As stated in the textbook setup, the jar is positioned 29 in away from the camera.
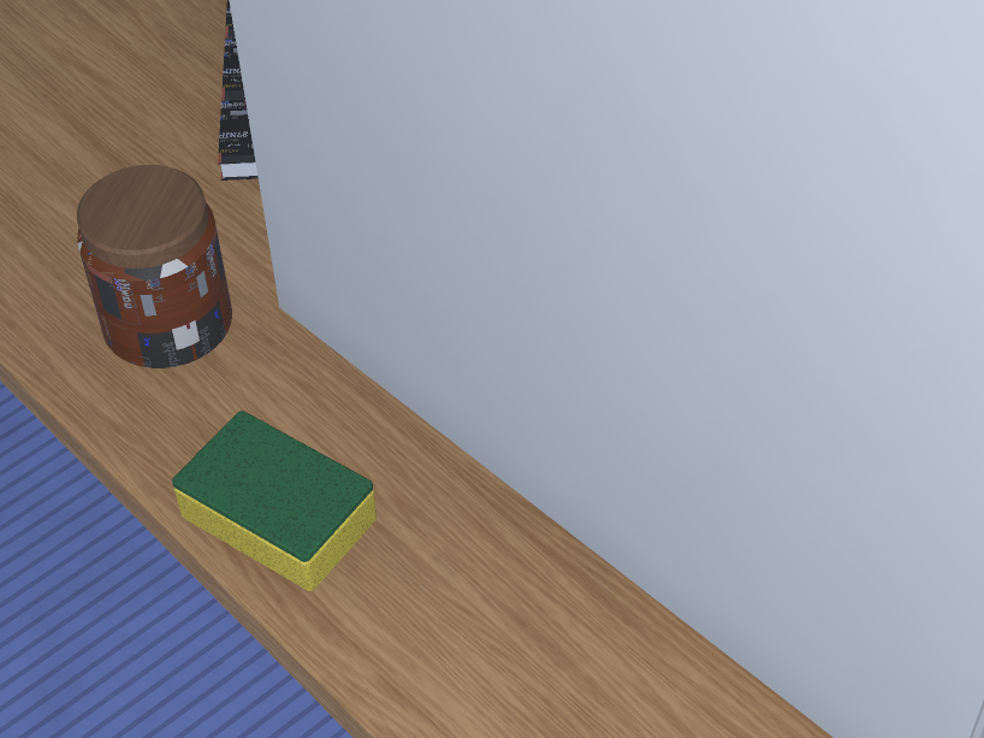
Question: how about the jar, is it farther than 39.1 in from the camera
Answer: No.

